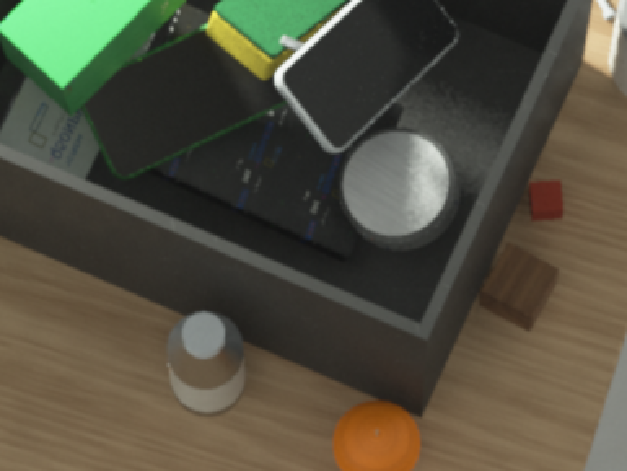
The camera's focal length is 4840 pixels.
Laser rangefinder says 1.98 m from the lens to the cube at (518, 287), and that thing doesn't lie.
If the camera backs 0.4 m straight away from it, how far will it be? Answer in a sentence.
That would be 2.38 m.
